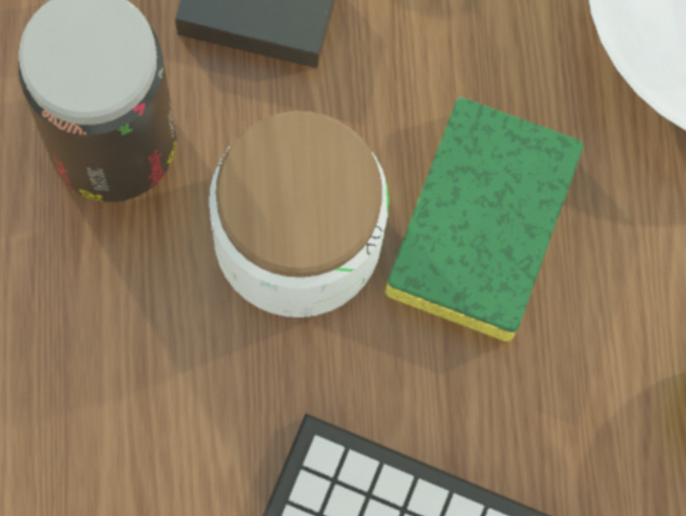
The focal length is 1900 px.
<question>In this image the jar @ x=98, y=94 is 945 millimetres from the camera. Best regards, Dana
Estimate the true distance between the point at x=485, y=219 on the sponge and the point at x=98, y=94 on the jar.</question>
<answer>243 millimetres.</answer>
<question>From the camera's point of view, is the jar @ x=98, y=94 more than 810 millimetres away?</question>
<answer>Yes.</answer>
